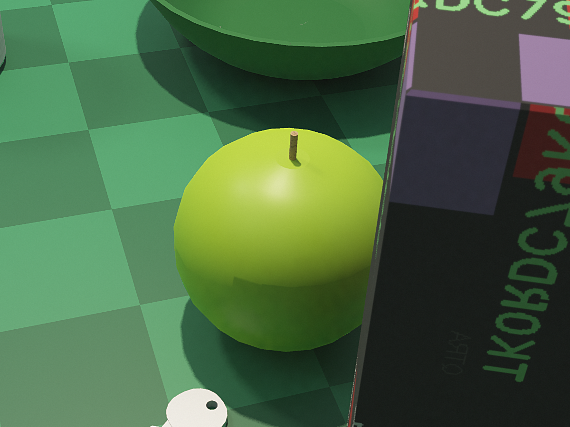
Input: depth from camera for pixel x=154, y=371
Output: About 360 mm.
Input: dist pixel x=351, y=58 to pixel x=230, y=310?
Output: About 158 mm.
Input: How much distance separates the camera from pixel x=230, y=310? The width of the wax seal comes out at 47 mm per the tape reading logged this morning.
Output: About 334 mm.
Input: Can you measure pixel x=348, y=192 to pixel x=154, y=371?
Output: About 95 mm.
